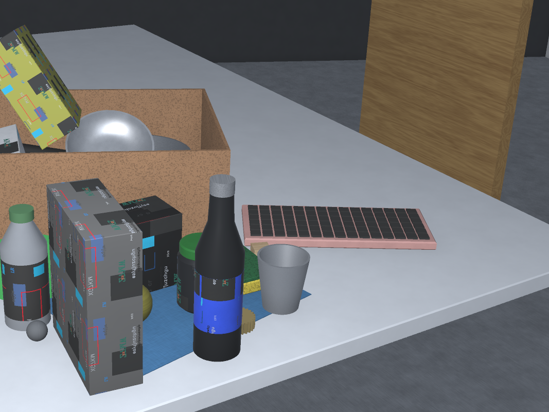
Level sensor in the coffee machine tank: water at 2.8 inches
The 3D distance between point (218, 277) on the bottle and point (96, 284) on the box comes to 6.1 inches.
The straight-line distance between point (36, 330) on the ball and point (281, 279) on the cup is 12.6 inches.
